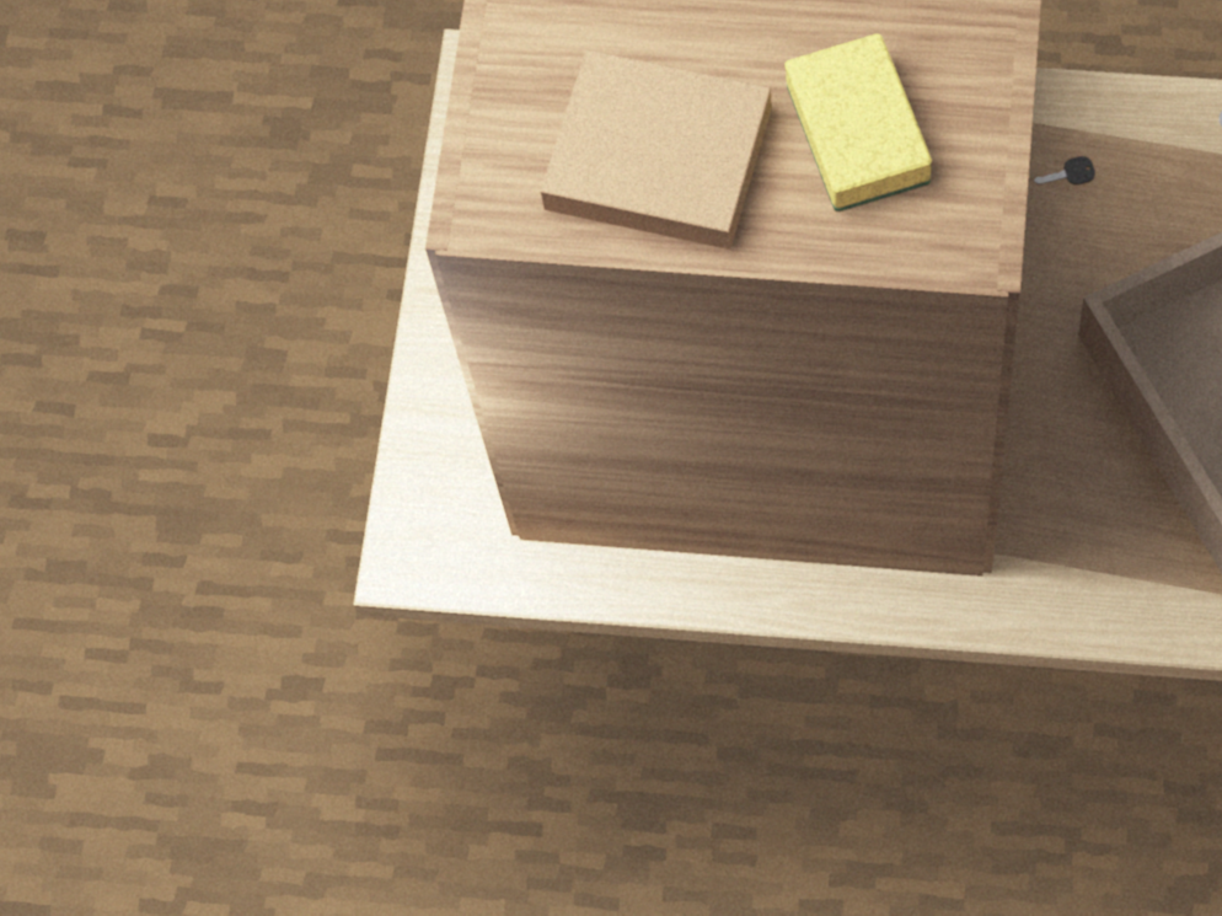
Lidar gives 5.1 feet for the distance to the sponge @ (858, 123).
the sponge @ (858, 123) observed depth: 5.1 feet.
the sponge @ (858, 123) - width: 0.2 feet.
